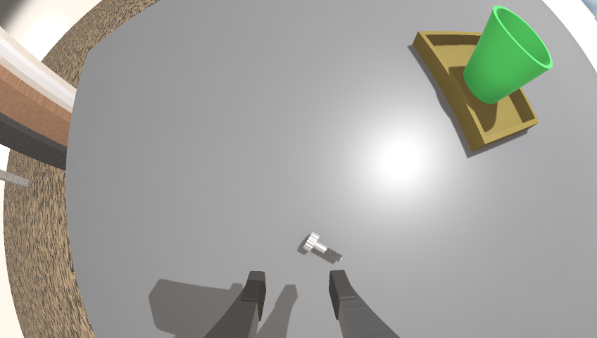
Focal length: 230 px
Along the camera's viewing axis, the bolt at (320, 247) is 12.9 centimetres out.
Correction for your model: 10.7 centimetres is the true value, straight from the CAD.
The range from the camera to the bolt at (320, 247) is 10.7 centimetres.
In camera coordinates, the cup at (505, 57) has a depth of 8.2 centimetres.
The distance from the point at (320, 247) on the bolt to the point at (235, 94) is 11.1 centimetres.
